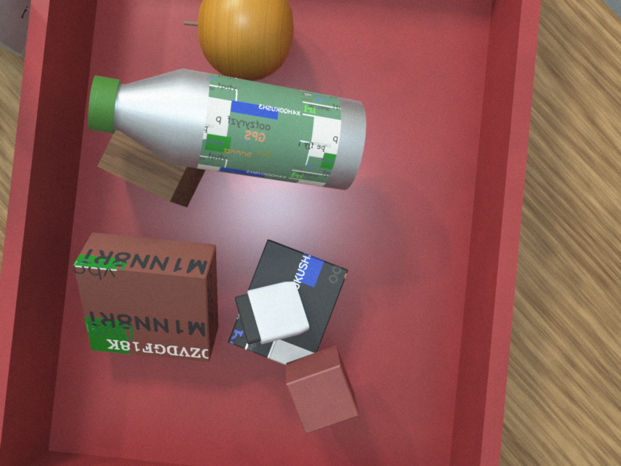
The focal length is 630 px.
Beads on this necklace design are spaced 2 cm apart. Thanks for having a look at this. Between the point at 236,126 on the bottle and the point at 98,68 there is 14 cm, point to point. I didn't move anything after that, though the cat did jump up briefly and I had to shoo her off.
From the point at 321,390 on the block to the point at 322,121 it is 13.6 cm.
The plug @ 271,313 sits 33.6 cm from the camera.
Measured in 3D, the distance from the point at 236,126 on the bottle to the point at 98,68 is 14 cm.
